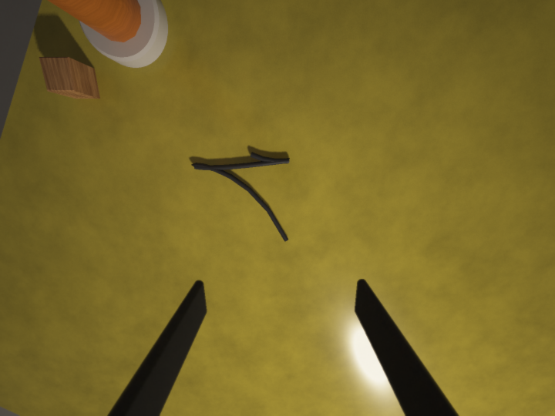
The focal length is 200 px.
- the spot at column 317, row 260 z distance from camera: 30.2 centimeters
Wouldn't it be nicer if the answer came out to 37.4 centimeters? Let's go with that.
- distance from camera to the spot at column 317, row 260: 30.2 centimeters
